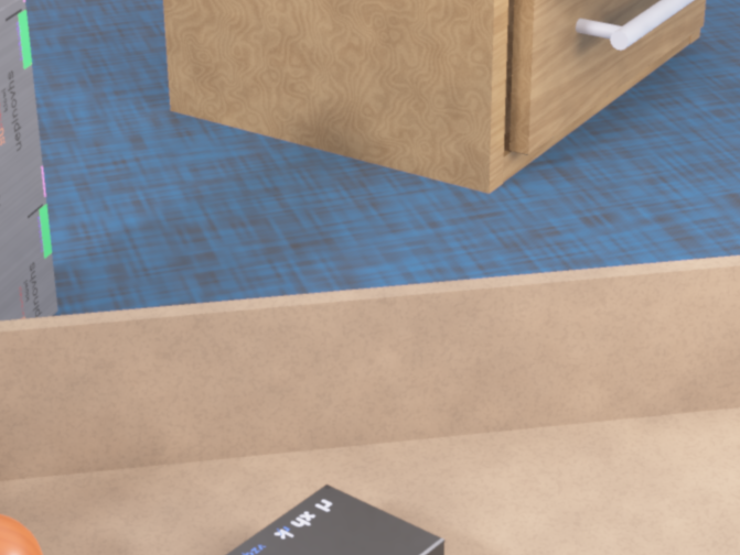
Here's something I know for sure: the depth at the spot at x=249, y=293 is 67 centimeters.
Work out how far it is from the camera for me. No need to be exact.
67 centimeters

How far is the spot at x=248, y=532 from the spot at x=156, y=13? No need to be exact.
47 centimeters

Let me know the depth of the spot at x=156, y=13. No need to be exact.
94 centimeters

